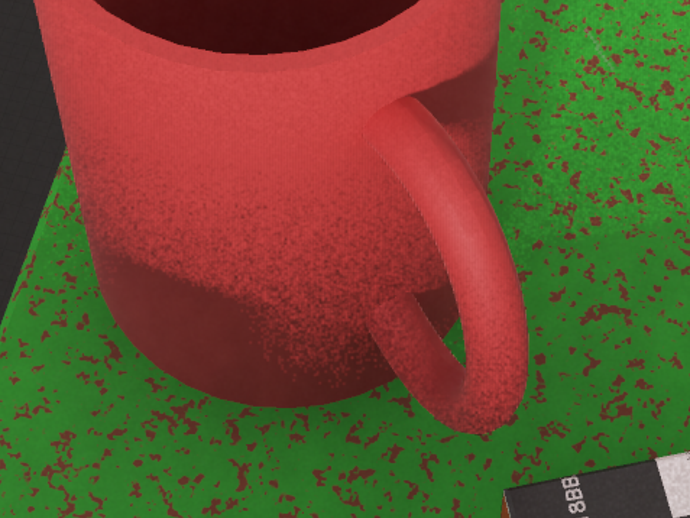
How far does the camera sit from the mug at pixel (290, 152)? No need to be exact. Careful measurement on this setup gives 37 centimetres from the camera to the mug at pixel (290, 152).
No need to estimate: it's 37 centimetres.
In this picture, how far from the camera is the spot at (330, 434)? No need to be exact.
45 centimetres.
